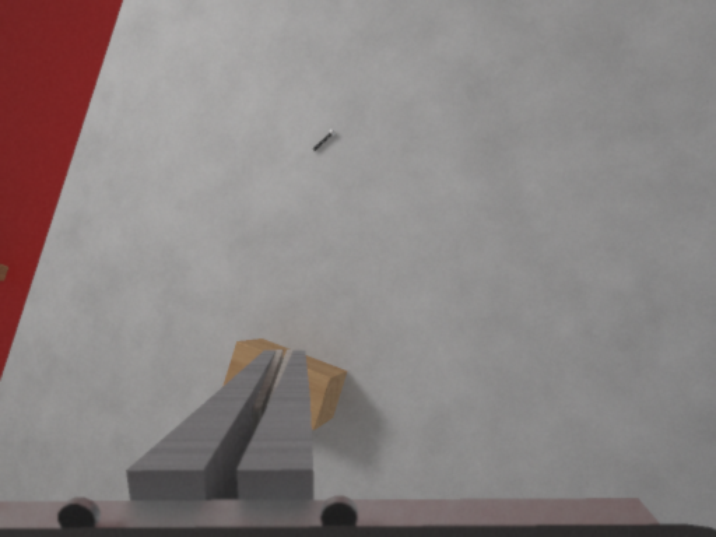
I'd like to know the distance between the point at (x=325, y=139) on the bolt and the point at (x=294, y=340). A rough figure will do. 8 inches
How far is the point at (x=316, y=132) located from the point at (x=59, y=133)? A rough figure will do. 68 inches
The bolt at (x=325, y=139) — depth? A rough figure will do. 18 inches
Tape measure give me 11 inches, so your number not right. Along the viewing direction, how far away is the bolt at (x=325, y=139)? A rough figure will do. 11 inches
